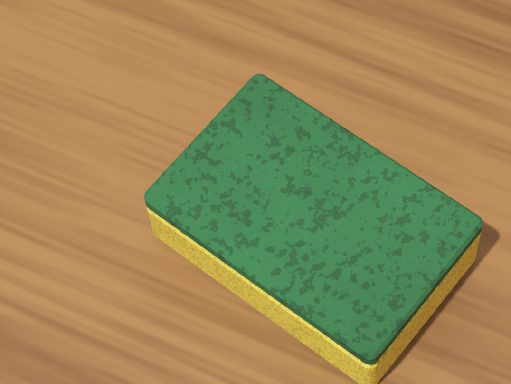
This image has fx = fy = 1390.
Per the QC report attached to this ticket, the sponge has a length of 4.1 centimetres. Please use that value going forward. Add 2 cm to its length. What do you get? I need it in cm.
6.1 cm

